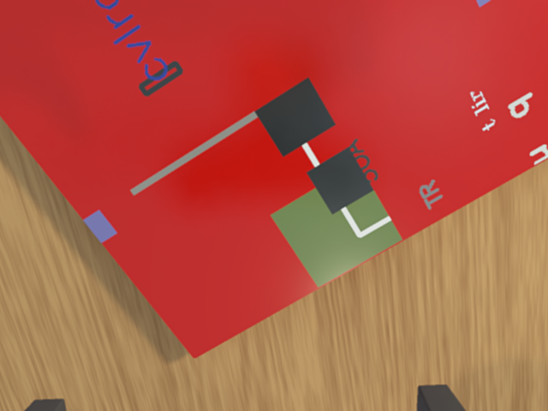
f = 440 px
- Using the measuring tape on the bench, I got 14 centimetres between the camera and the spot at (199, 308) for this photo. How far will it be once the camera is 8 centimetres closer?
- 6 centimetres
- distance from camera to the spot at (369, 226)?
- 13.2 centimetres
